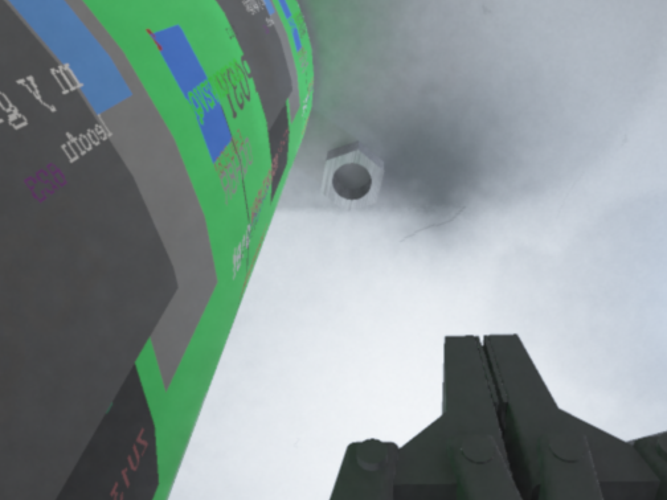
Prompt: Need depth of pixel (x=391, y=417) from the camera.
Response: roughly 0.159 m

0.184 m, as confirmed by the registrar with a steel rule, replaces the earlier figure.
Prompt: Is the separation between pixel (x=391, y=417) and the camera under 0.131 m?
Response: no

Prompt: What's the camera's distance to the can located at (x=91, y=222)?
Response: roughly 0.028 m

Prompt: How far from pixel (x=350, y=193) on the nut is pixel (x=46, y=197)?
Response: roughly 0.117 m

